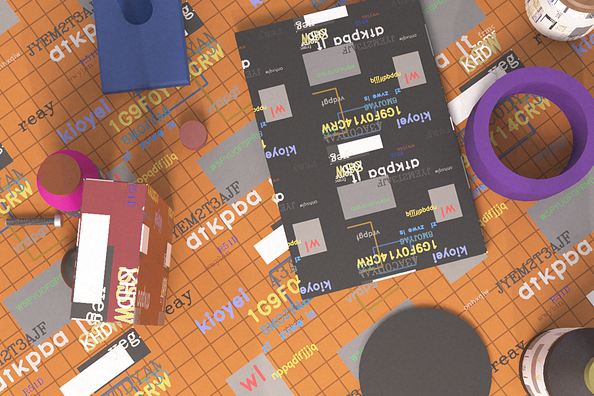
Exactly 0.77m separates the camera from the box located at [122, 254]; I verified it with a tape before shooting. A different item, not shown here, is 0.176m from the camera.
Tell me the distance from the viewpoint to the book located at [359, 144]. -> 0.96m
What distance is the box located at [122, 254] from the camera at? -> 0.77m
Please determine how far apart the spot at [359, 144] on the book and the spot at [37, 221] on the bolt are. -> 0.261m
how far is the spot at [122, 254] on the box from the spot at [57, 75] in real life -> 0.259m
